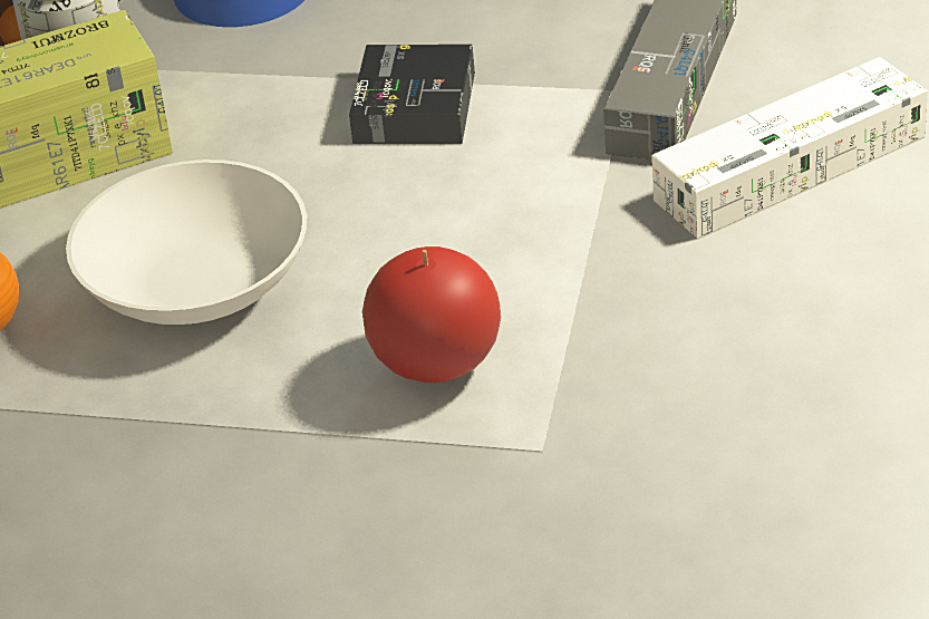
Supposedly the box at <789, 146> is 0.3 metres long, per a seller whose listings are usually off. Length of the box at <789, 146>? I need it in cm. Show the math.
Depth ≈ 148.9 cm
Edges: (658, 204), (921, 87)
Size in pixels = √((921 - 658)² + (204 - 87)²) = 288 px
Focal length ≈ 2340 px
Real size = depth × size in pixels / focal length = 148.9 × 288 / 2340 = 18.3 cm
